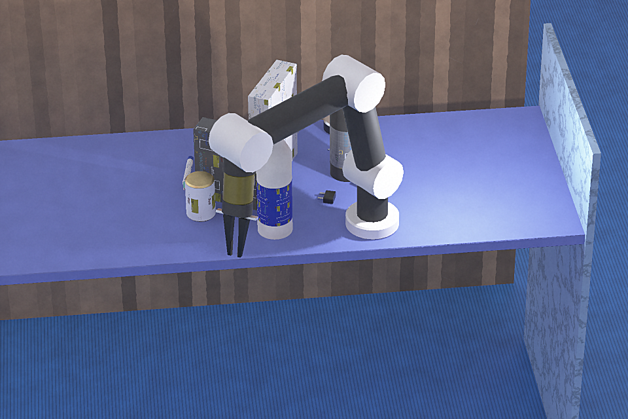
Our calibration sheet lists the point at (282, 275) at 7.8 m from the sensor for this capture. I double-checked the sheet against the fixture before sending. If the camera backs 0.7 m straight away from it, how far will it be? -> 8.5 m
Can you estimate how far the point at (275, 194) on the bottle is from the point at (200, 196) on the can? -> 0.25 m
